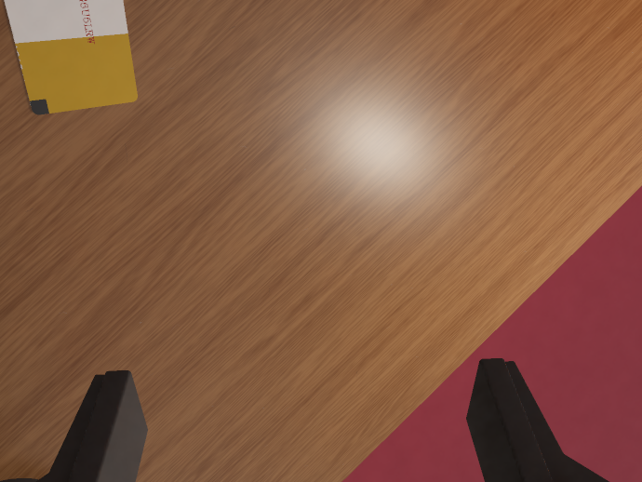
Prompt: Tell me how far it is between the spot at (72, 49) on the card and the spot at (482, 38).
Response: 28.5 centimetres

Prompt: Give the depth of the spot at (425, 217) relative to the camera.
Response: 48 centimetres

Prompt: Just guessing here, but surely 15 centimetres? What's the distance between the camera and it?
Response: 48 centimetres

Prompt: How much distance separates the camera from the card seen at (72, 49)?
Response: 28.8 centimetres

